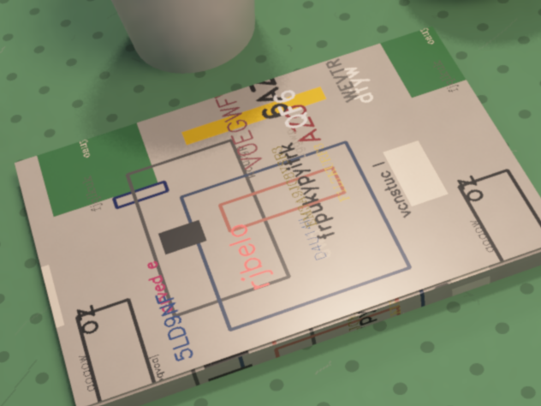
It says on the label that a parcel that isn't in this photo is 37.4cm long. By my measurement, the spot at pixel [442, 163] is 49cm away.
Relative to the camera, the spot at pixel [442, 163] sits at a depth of 49cm.
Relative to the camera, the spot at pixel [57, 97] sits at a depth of 55.8cm.
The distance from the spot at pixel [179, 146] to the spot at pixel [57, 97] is 7.5cm.
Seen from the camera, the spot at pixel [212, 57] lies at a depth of 55cm.
